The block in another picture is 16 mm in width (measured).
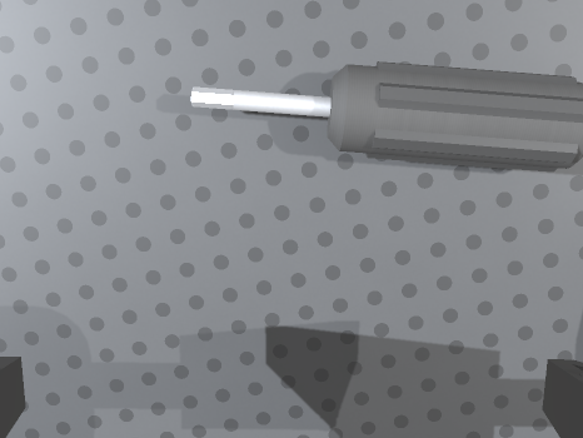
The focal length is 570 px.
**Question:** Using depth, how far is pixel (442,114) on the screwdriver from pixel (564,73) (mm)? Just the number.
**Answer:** 42

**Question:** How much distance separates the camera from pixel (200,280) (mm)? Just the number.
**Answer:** 157

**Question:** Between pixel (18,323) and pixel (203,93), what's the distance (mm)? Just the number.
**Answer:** 86

